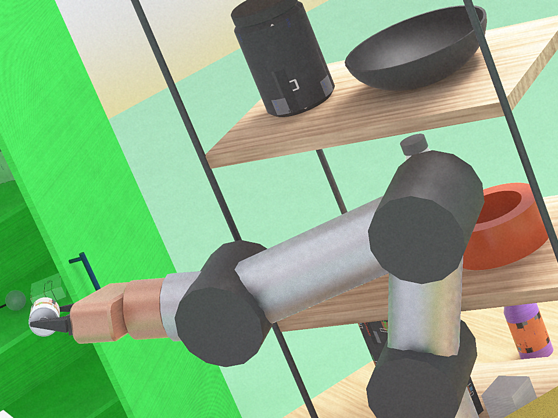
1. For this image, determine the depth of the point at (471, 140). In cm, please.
494
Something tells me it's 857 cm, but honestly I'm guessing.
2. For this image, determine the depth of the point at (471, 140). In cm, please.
494
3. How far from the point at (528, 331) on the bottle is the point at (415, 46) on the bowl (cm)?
43
